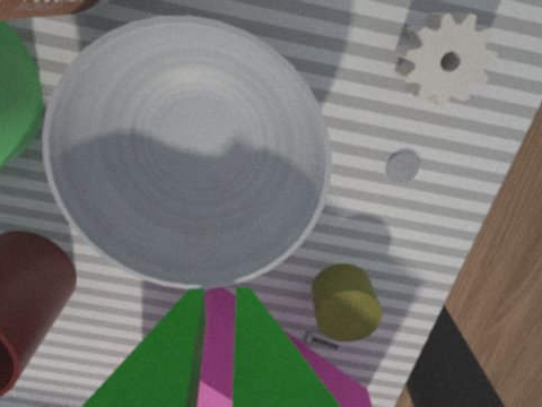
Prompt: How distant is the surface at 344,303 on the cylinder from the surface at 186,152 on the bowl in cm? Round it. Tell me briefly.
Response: My estimate is 14 cm.

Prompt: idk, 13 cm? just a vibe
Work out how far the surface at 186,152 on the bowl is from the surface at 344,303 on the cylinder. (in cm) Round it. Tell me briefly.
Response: approx 14 cm

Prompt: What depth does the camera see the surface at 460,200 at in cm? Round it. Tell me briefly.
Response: 28 cm from the camera.

